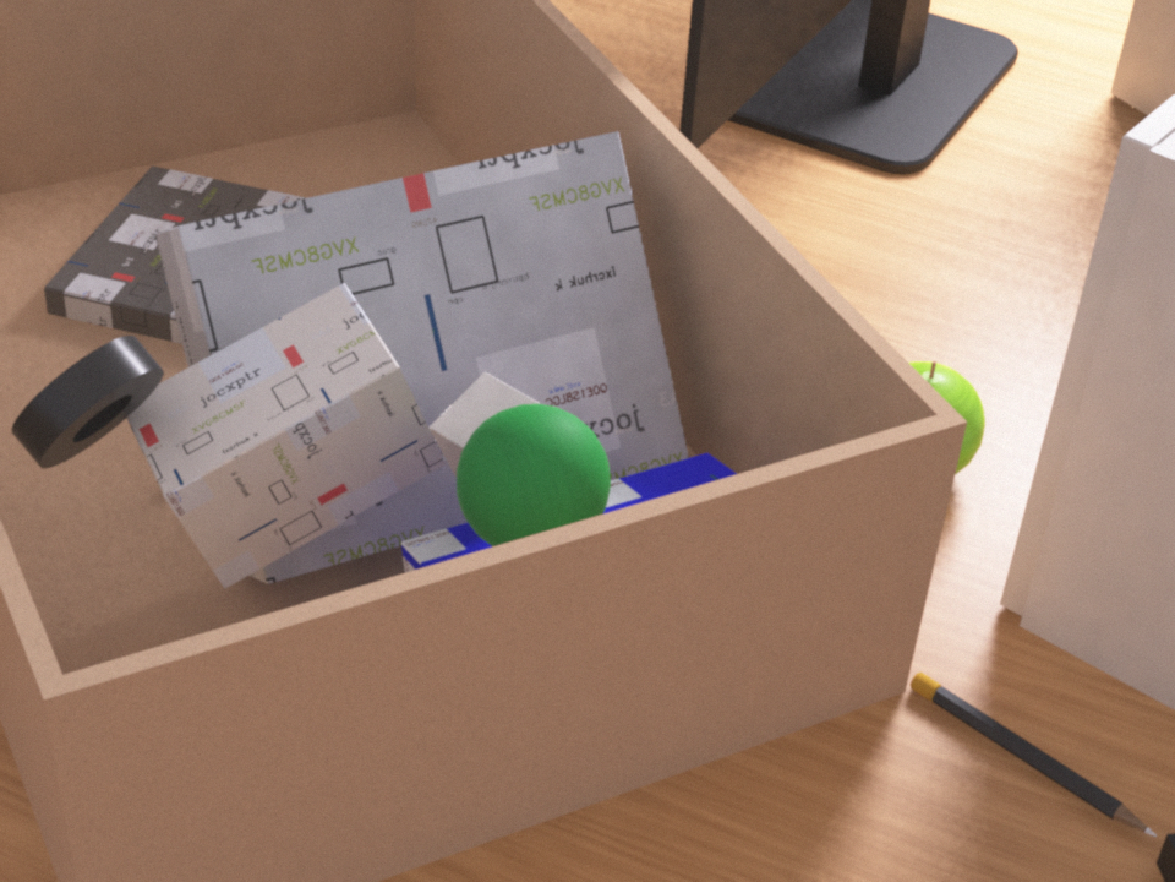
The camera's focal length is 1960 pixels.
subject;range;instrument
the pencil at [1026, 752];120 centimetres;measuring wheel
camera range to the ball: 106.4 centimetres
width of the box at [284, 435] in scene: 15.1 centimetres
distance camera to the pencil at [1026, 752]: 120 centimetres
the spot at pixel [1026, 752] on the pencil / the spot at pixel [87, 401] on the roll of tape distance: 59.7 centimetres
